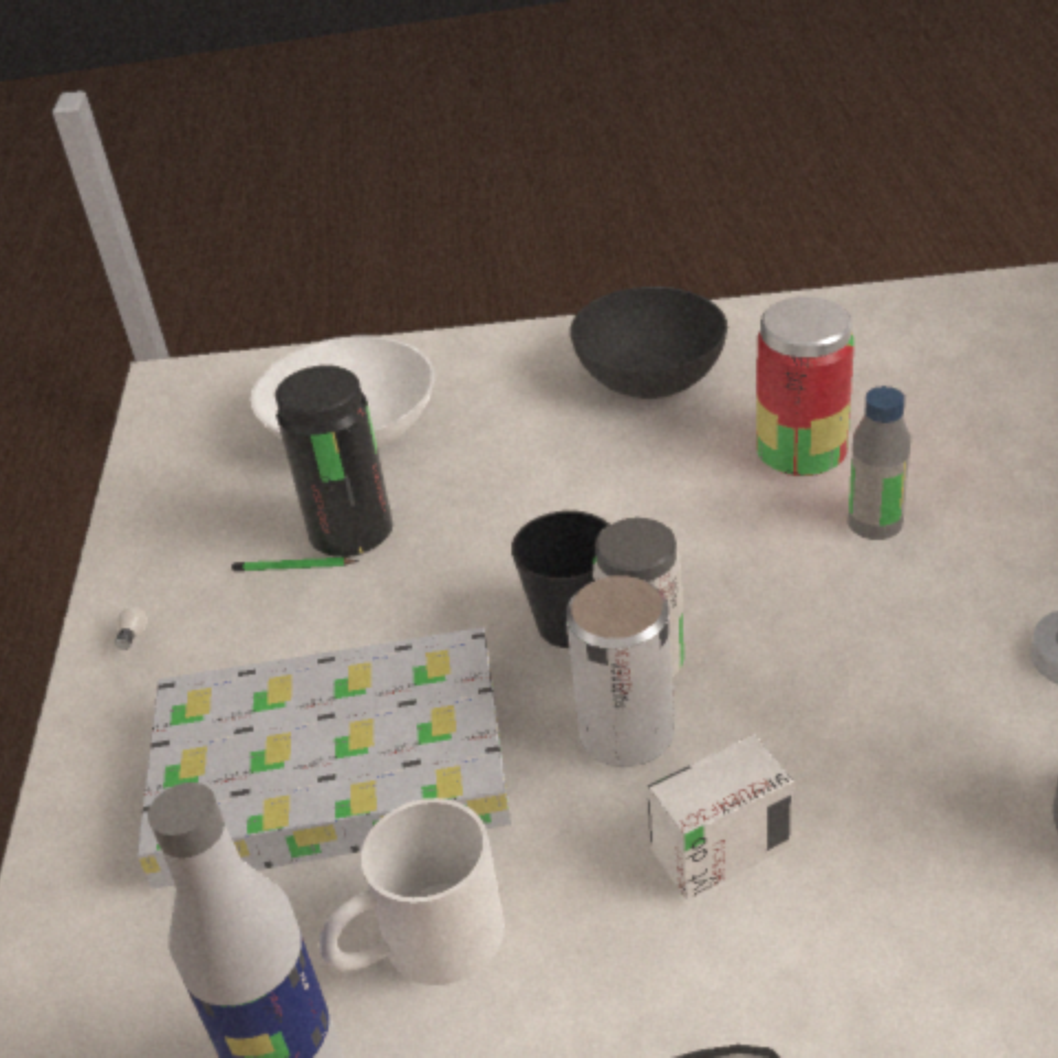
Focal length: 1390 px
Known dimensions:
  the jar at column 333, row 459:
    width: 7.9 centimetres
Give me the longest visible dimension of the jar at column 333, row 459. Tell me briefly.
It's 18.5 centimetres long.

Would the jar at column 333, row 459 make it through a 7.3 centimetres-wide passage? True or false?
False

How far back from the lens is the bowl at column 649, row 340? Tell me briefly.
160 centimetres.

